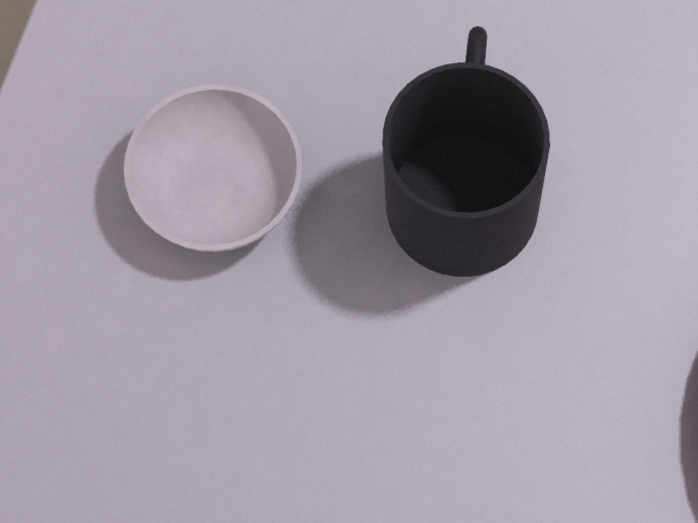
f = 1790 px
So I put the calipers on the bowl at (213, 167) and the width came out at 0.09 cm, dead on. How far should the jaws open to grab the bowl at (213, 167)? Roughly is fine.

About 0.09 metres, going by the photo. Is 0.09 cm a typo?

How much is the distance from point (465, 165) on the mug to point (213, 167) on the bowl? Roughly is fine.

about 0.14 metres

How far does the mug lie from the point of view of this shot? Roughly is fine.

about 0.99 metres

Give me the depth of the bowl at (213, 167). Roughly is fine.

about 0.99 metres

